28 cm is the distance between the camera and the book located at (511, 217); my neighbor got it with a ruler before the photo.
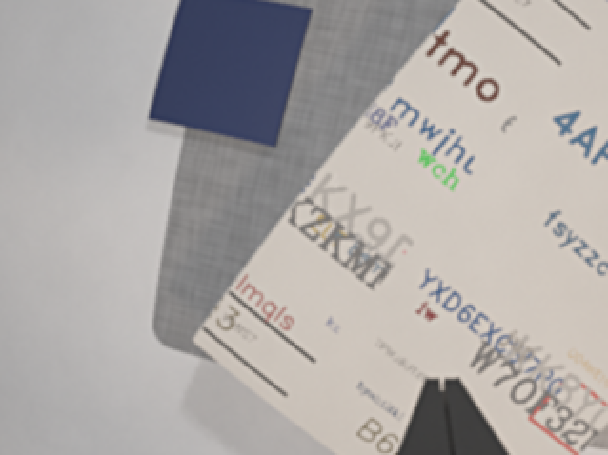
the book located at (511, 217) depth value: 28 cm.
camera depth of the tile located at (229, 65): 35 cm.
